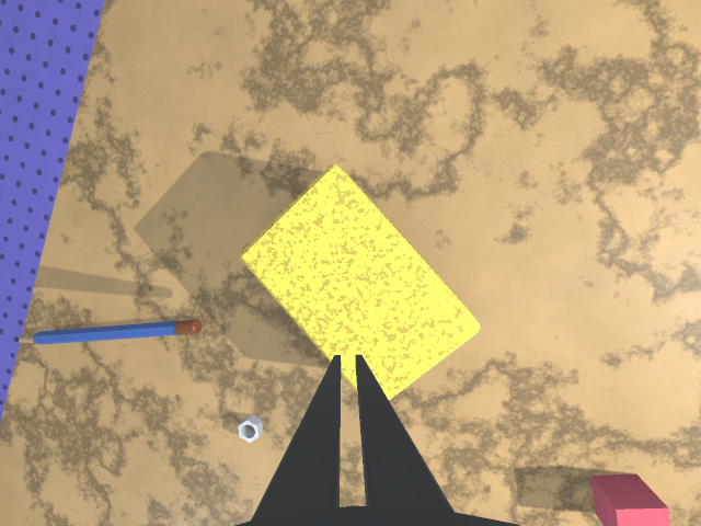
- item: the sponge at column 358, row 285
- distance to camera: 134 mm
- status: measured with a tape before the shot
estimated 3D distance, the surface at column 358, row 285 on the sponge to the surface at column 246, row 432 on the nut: 115 mm.
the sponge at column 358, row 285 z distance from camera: 134 mm.
